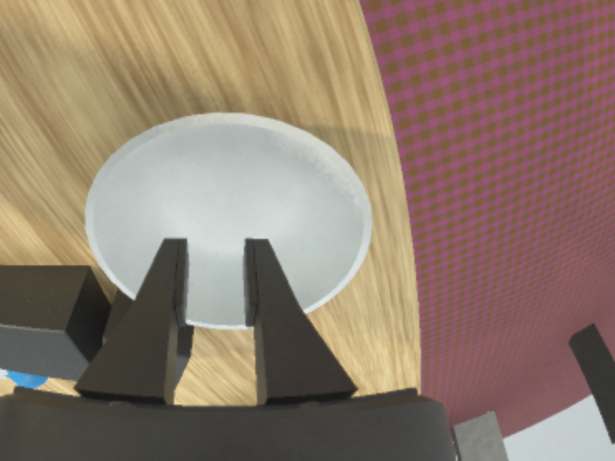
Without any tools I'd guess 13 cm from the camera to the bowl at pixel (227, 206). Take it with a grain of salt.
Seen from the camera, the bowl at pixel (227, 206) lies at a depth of 14.6 cm.
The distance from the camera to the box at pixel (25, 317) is 13.7 cm.
